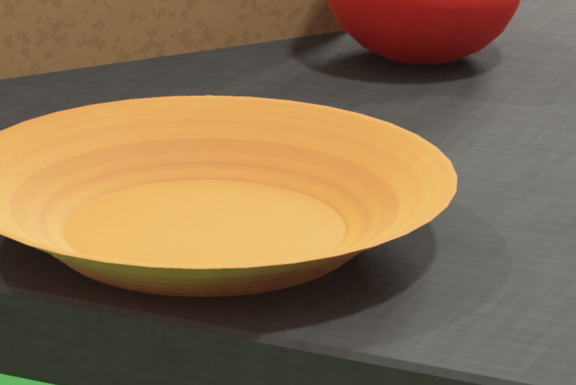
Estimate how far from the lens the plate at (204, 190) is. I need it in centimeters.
91.2 centimeters.
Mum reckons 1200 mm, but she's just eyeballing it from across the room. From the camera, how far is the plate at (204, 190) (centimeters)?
91.2 centimeters.
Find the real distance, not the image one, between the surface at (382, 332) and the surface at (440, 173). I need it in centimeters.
8.4 centimeters.
